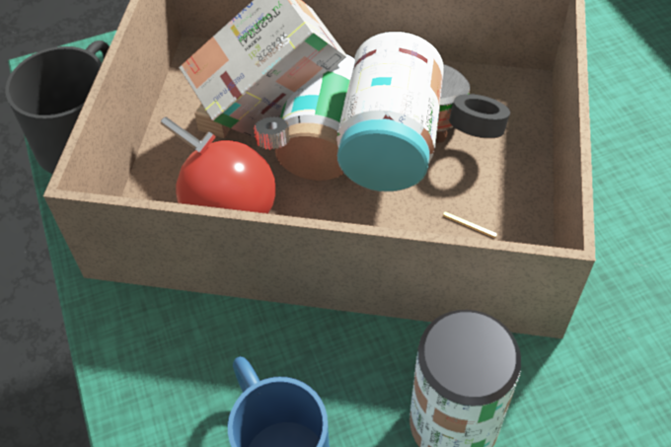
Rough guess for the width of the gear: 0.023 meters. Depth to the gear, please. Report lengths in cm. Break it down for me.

True size ~ 2.8 cm
Endpoints: (255, 132), (288, 132)
Apparent size = 288 - 255 = 33 px
Focal length ~ 860 px
Distance from the camera = focal length * true size / apparent size = 860 * 2.8 / 33 = 73.0 cm
